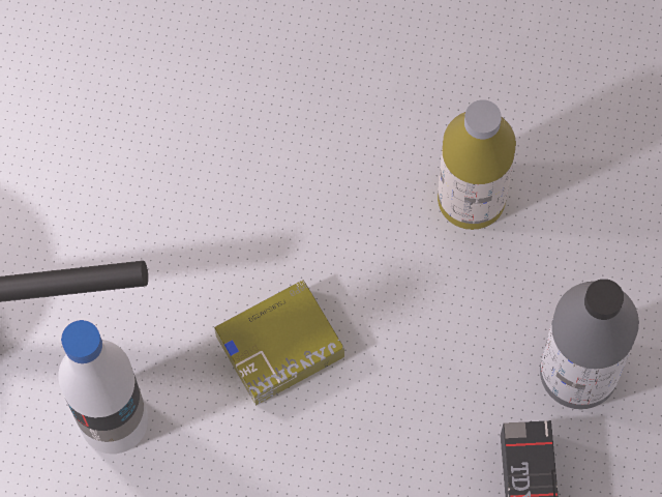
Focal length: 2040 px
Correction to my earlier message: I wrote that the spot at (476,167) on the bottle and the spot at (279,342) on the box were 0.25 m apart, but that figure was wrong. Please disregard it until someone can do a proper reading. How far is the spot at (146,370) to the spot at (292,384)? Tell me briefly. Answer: approx 0.13 m
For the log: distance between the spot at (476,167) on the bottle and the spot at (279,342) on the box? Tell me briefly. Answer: Roughly 0.23 m.
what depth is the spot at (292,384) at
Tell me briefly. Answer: Around 1.79 m.
